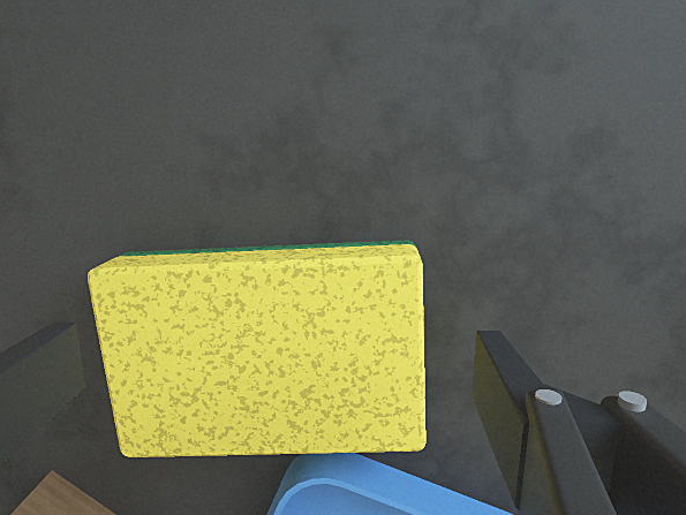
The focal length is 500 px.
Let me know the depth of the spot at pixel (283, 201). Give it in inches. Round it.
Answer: The spot at pixel (283, 201) sits about 7 inches away.
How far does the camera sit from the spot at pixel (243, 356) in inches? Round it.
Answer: Around 7 inches.
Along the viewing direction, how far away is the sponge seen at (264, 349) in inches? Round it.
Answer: Depth: 7 inches.
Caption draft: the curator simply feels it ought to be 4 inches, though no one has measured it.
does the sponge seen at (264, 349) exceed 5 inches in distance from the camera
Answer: Yes.
